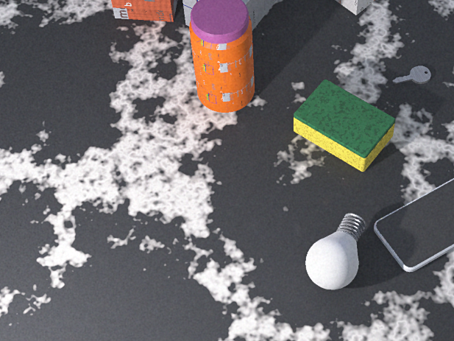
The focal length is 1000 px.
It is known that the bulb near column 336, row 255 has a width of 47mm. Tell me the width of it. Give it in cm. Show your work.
Actual size = 4.7 cm (as stated)
Answer: 4.7 cm
